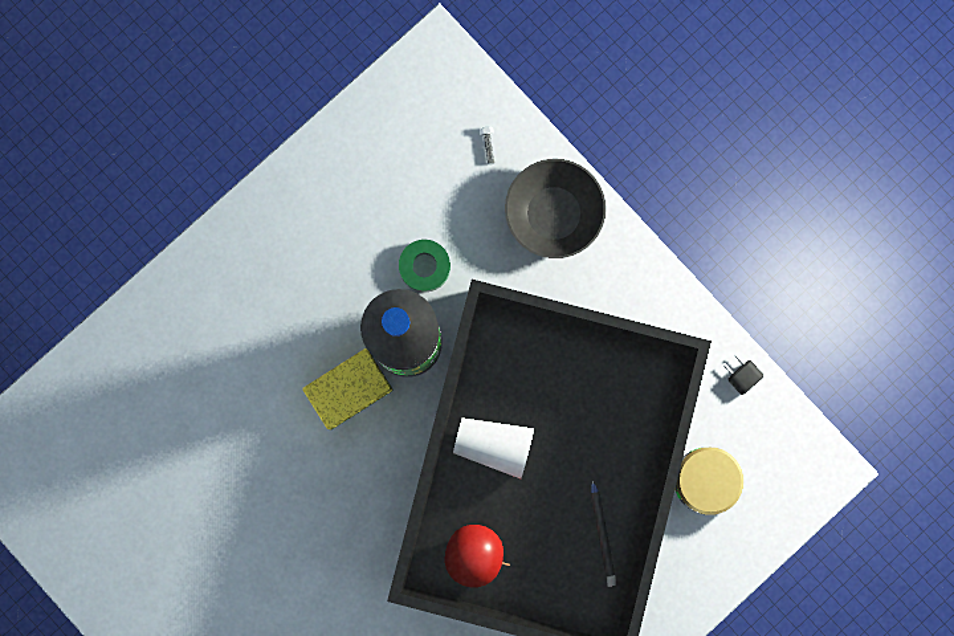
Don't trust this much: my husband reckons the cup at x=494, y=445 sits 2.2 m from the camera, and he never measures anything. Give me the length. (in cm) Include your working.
Depth: about 195.5 cm
Edges: (457, 435), (527, 453)
Size in the image = sqrt((527 - 457)^2 + (453 - 435)^2) = 72 px
Focal length: about 1580 px
Real size = depth * size in the image / focal length = 195.5 * 72 / 1580 = 8.9 cm
